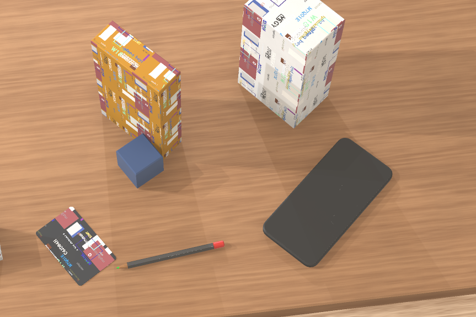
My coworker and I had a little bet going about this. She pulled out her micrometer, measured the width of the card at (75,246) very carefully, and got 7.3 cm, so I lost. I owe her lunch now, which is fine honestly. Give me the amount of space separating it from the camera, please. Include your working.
Real span = 7.3 cm (your figure)
Endpoints: (57, 260), (93, 231)
Span in the image = √((93 - 57)² + (260 - 231)²) = 46 px
Focal length ≈ 1090 px
Distance from the camera = focal length · real span / span in the image = 1090 · 7.3 / 46 = 173.0 cm
